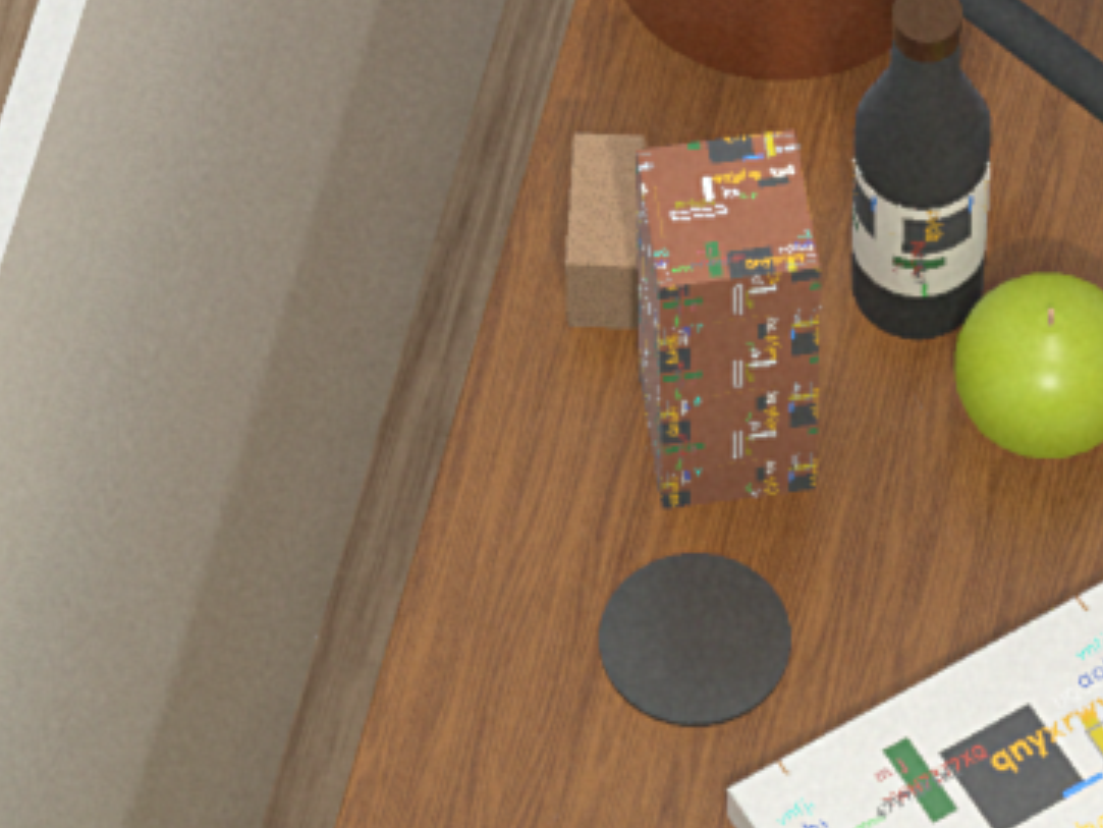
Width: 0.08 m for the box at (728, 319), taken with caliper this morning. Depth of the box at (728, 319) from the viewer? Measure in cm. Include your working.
Physical size ≈ 8.0 cm, as given
Opposite edges: (638, 321), (816, 317)
Size in the image = √((816 - 638)² + (321 - 317)²) = 178 px
Focal length ≈ 8500 px
Distance from the camera = focal length × physical size / size in the image = 8500 × 8.0 / 178 = 382.0 cm
